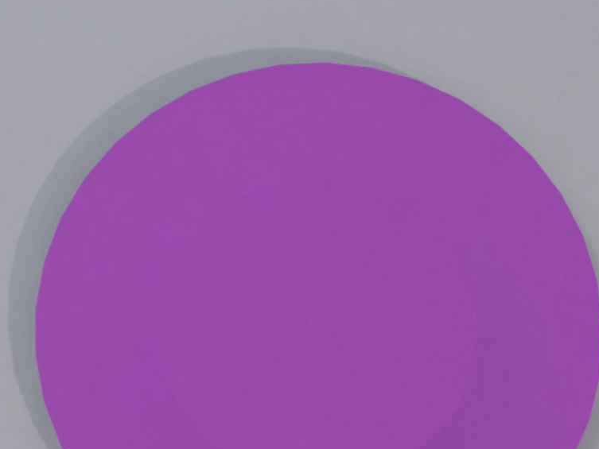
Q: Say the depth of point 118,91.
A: 63.2 cm
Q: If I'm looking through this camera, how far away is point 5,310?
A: 59.9 cm
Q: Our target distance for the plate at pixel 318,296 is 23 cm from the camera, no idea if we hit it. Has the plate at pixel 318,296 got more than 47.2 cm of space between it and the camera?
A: yes
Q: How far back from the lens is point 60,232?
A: 59.5 cm
